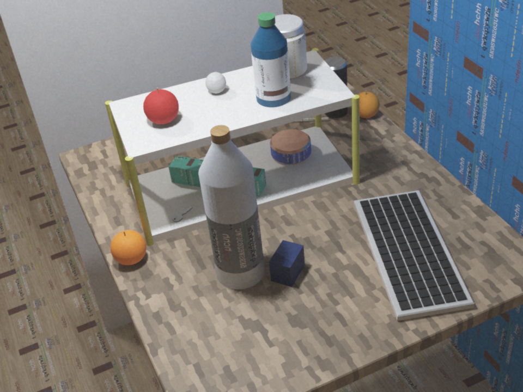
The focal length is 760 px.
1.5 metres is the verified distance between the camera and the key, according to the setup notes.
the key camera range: 1.5 metres
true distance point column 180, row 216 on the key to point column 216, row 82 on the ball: 0.3 metres
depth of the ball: 1.5 metres
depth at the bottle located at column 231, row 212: 1.2 metres
